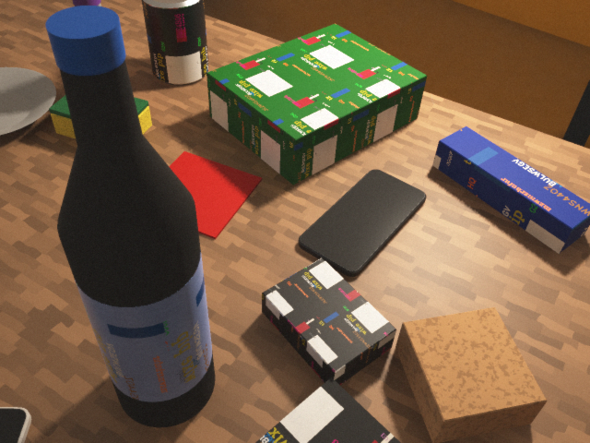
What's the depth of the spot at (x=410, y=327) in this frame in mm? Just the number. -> 461
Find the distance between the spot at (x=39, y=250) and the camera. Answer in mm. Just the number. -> 551
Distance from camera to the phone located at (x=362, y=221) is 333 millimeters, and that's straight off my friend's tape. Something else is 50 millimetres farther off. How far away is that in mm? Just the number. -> 383
